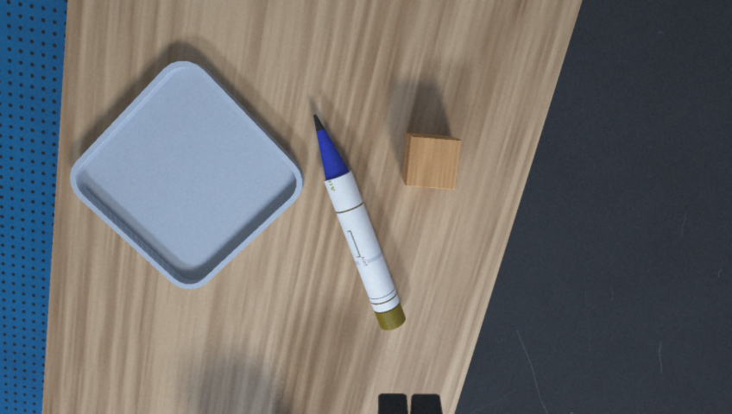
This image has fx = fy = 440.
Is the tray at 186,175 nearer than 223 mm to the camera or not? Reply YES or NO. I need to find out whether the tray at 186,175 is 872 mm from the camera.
NO
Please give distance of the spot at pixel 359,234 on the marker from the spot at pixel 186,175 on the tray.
Around 113 mm, point to point.
